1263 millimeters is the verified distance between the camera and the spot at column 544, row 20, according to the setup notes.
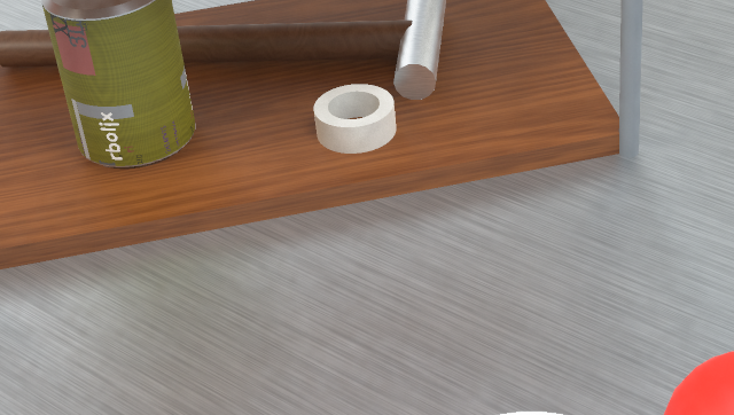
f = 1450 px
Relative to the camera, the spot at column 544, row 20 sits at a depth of 1263 millimeters.
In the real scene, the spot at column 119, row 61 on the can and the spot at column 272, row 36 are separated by 188 millimeters, point to point.
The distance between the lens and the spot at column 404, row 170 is 1097 millimeters.
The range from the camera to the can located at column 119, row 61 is 1071 millimeters.
